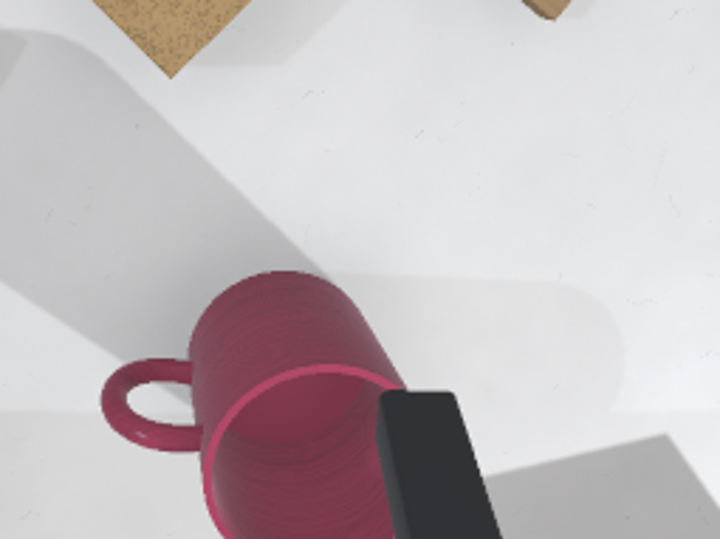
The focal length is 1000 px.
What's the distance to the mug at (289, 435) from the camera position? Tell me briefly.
0.456 meters, roughly.
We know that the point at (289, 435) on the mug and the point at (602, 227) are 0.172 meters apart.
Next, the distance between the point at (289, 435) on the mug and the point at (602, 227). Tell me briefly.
0.172 meters, as you mentioned.
